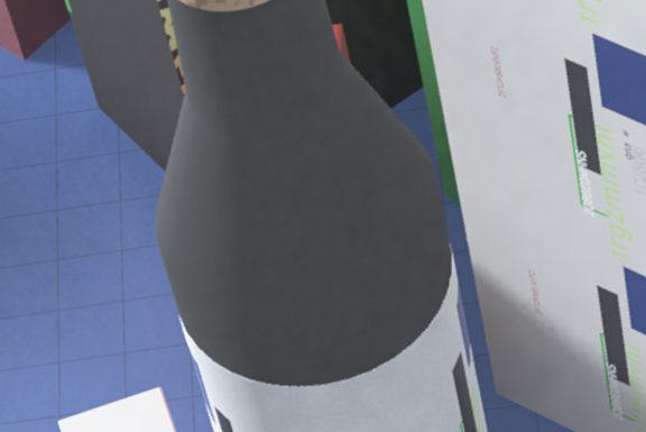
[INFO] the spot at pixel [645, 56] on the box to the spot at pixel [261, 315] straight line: 95 millimetres
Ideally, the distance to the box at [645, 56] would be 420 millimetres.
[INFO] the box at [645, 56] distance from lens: 673 millimetres
